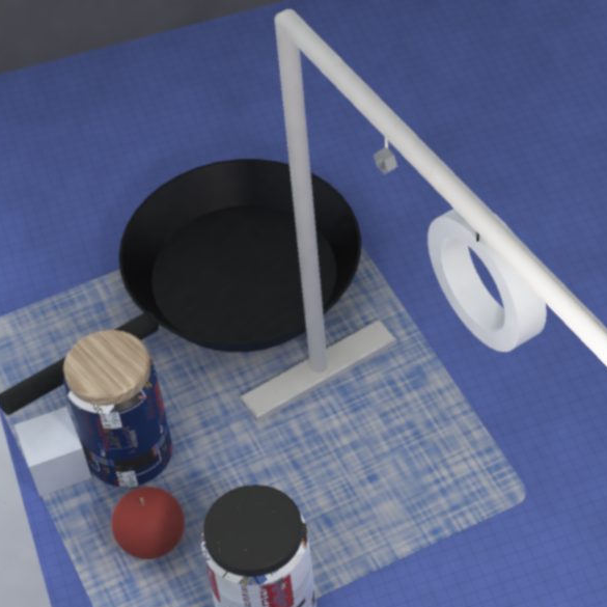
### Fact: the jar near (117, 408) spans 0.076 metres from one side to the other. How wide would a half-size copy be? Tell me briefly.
It works out to 0.038 metres.

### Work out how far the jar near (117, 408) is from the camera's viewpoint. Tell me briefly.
1.41 metres.

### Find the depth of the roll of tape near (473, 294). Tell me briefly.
The depth is 1.209 metres.

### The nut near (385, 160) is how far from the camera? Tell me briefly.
1.173 metres from the camera.

